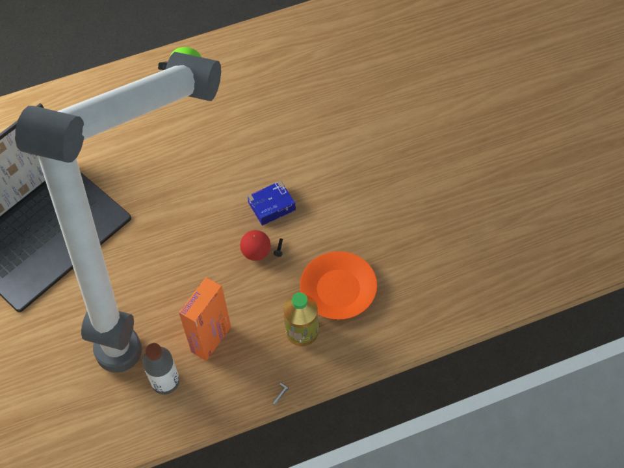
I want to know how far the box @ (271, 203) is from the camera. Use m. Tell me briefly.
Around 2.23 metres.
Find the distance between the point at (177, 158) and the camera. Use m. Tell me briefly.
About 2.34 metres from the camera.
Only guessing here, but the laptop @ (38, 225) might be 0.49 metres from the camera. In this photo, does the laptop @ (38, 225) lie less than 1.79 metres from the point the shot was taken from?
No.
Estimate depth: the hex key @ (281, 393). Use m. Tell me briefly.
About 2.03 metres from the camera.
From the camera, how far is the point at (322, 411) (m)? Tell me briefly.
Around 2.67 metres.
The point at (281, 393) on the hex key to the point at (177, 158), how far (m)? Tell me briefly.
Approximately 0.63 metres.
